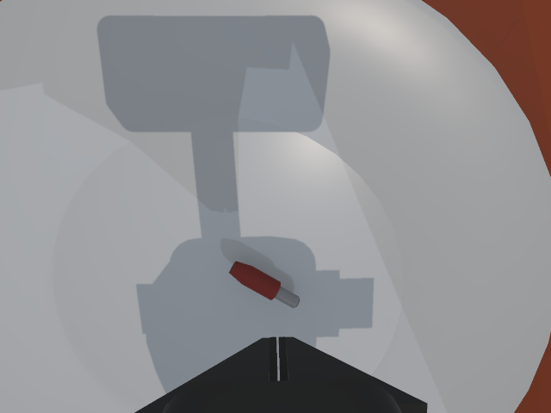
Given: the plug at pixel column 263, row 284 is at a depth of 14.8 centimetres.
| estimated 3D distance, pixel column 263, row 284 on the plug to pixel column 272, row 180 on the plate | 4.3 centimetres |
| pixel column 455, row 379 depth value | 15.9 centimetres |
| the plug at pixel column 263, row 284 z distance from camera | 14.8 centimetres |
